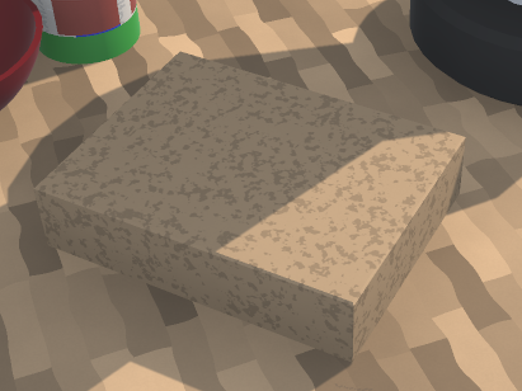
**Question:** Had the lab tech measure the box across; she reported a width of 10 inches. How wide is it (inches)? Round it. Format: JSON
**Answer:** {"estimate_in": 10}

